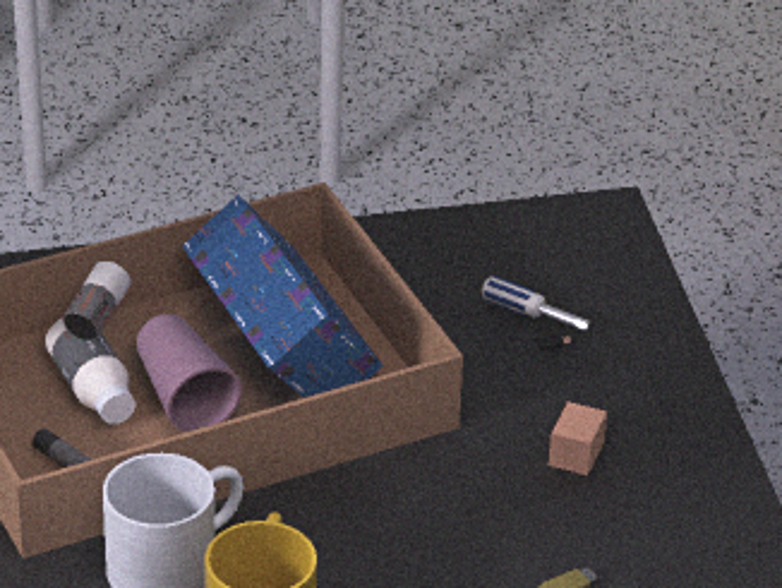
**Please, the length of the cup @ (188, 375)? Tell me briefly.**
0.1 m, roughly.

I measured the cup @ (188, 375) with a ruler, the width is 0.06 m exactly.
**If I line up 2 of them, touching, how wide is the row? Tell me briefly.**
That comes to 0.12 m.

